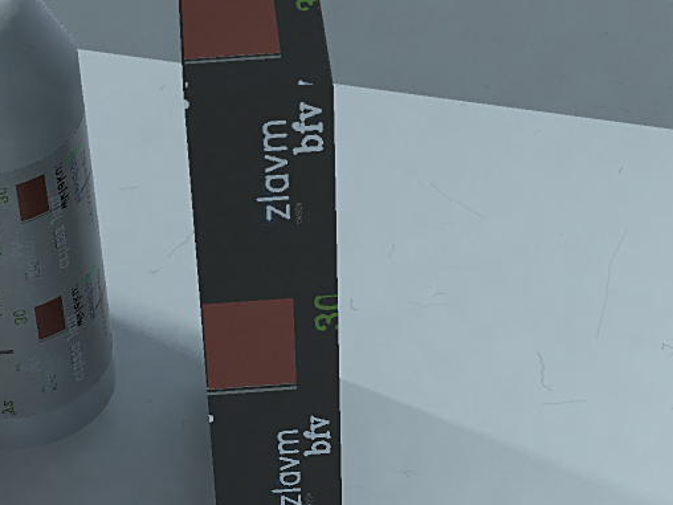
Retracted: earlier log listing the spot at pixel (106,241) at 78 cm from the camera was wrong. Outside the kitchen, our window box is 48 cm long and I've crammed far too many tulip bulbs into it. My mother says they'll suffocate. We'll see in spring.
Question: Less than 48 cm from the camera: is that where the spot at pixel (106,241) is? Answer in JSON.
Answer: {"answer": false}

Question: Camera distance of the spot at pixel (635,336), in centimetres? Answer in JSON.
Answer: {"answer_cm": 71}

